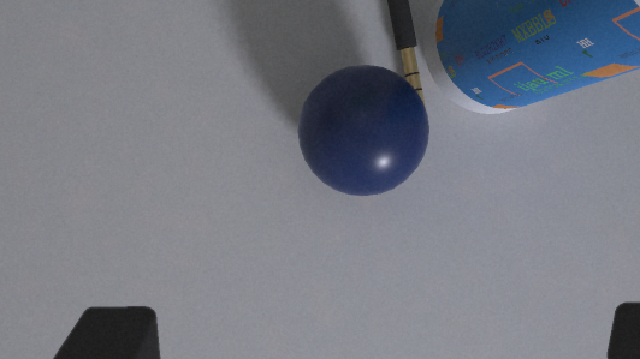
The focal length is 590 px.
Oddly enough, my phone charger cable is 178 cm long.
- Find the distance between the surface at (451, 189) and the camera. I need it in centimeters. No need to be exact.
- 28 cm.
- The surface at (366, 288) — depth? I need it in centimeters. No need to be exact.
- 27 cm.
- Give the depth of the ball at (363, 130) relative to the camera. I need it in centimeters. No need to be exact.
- 22 cm.
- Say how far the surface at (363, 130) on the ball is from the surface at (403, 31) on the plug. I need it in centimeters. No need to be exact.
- 7 cm.
